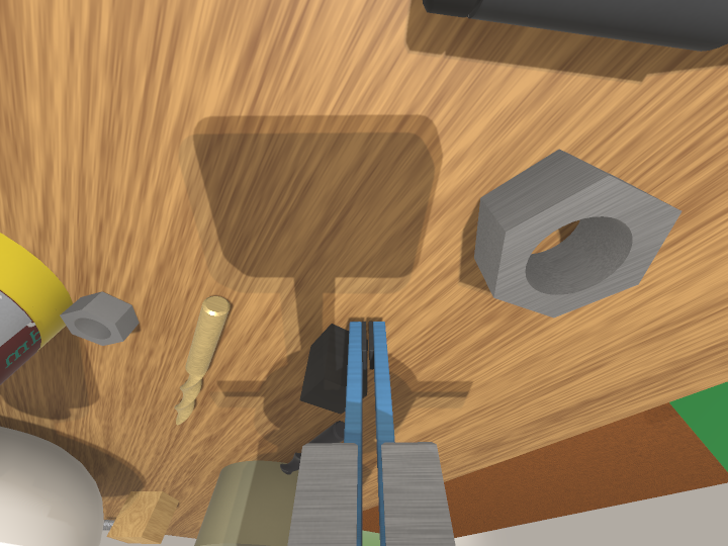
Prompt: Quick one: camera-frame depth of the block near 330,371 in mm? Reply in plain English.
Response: The block near 330,371 has a depth from the camera of 104 millimeters.

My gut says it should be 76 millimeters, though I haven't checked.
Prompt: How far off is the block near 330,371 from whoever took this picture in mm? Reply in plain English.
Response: The block near 330,371 sits 104 millimeters from the camera.

